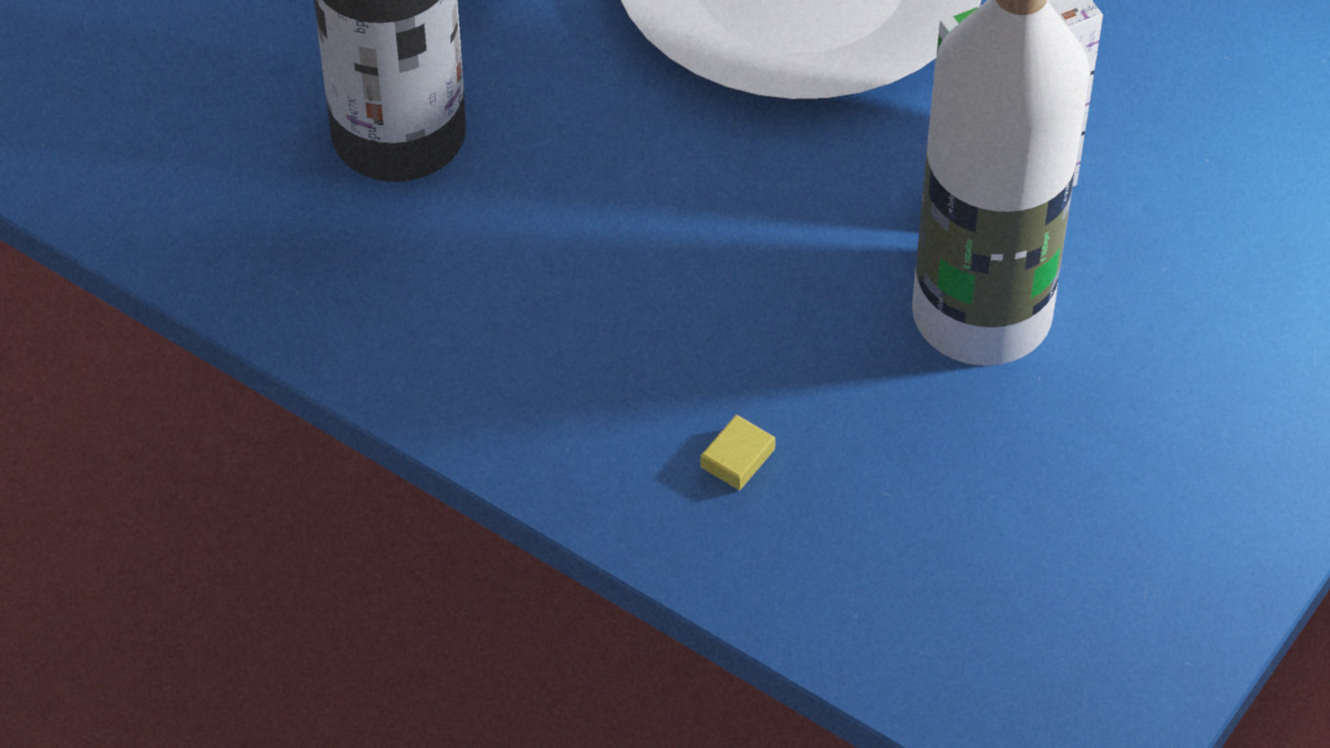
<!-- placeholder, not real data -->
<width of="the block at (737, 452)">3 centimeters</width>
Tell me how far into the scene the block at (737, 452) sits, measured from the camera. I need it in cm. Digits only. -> 213
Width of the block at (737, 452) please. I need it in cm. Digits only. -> 4
